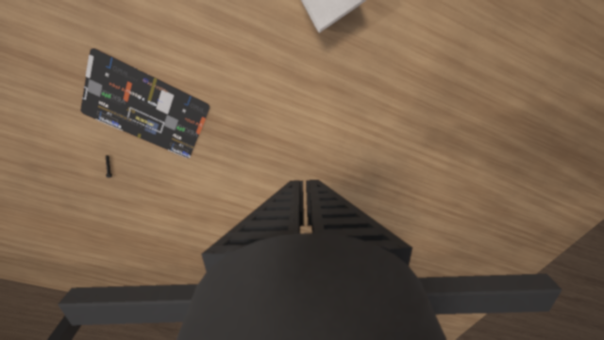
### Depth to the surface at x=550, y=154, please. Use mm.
245 millimetres, roughly.

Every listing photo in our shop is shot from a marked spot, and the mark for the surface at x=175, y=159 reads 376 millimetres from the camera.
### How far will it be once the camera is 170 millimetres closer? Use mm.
It works out to 206 millimetres.

